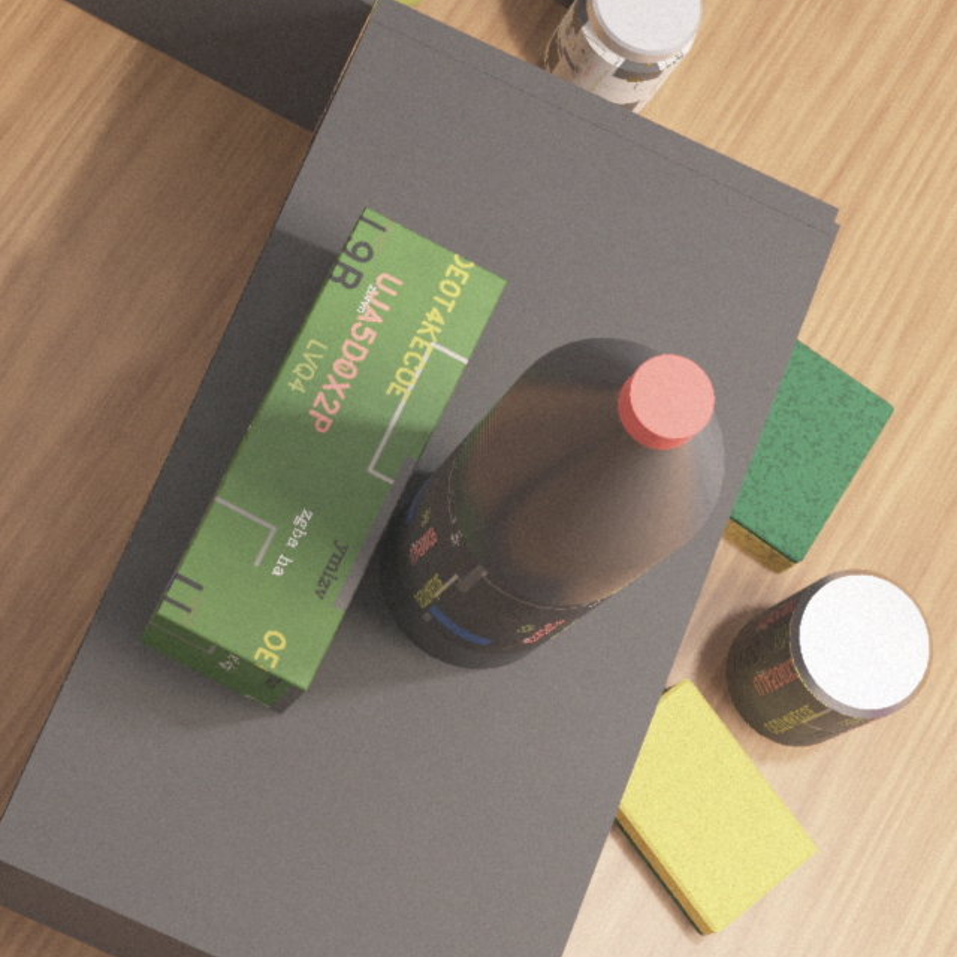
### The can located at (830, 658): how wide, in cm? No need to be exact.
7 centimetres

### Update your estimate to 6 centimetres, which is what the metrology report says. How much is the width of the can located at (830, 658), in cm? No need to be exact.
6 centimetres

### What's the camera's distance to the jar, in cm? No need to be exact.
119 centimetres

